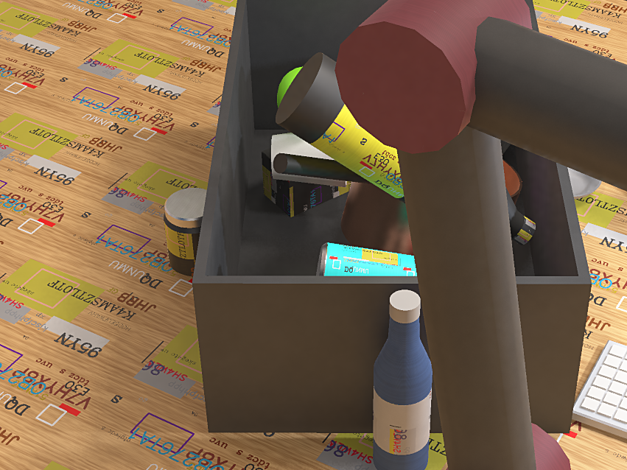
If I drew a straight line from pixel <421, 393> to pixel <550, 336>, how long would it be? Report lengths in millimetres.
Estimated: 149 millimeters.

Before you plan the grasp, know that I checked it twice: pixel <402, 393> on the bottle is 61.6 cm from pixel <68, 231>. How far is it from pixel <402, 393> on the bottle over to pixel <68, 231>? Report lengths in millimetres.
Straight line: 616 millimeters.

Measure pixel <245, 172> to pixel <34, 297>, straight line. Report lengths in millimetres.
I get 330 millimeters.

